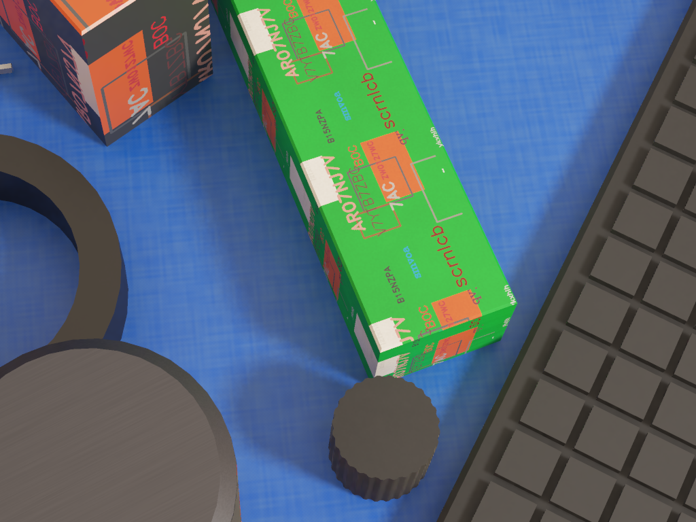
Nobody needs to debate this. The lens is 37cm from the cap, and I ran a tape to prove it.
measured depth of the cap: 37cm
